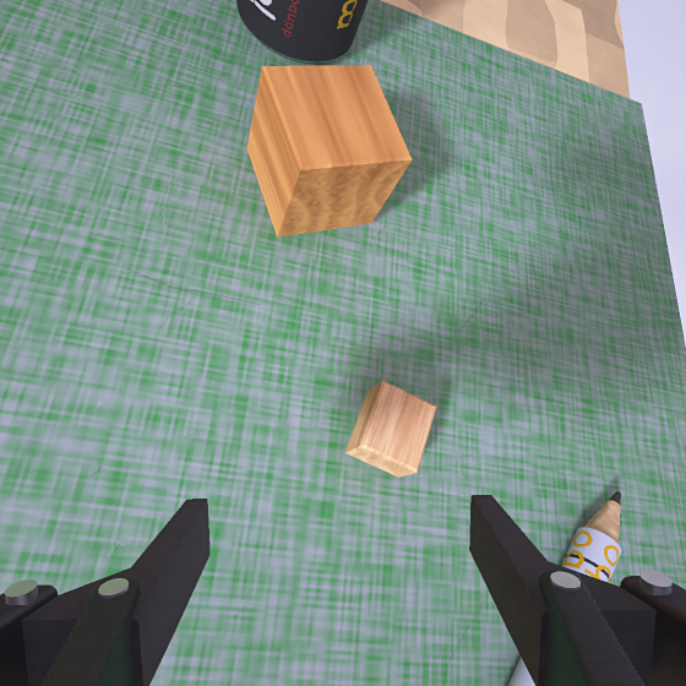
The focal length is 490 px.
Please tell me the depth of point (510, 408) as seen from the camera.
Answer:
23.2 cm
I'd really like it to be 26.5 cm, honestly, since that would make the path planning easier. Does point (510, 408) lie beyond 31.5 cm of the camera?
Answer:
no
